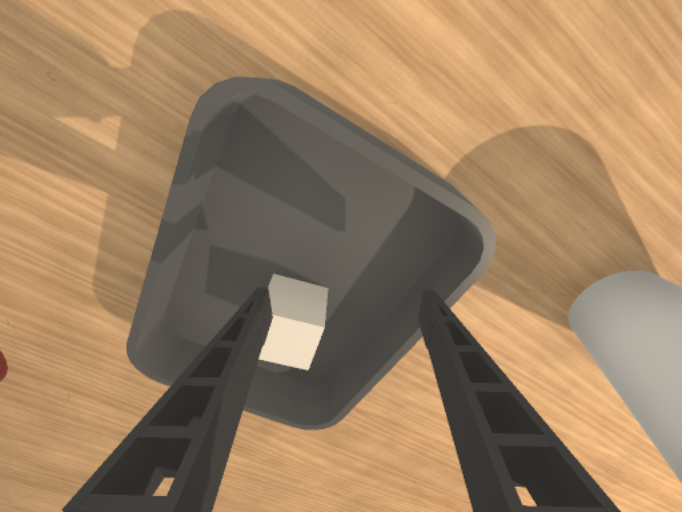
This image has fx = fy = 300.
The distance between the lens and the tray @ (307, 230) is 16.3 cm.
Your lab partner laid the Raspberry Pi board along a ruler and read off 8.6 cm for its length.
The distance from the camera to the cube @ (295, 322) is 15.1 cm.
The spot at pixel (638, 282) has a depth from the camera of 16.5 cm.
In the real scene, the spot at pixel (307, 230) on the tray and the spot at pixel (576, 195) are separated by 14.2 cm, point to point.
